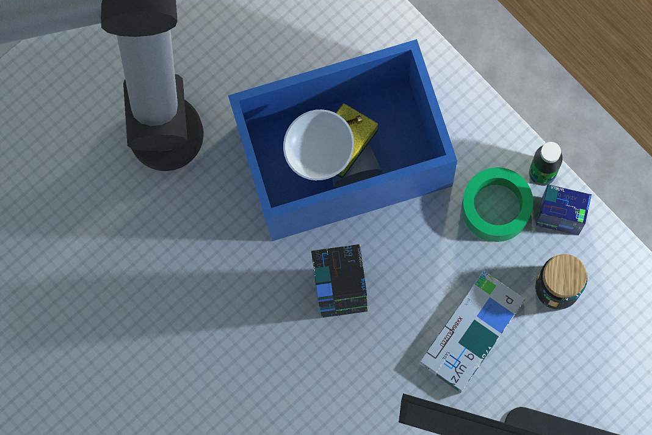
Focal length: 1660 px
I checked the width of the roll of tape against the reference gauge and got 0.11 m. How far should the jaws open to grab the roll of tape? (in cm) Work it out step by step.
True span = 11.0 cm, as given
So the width is 11.0 cm.
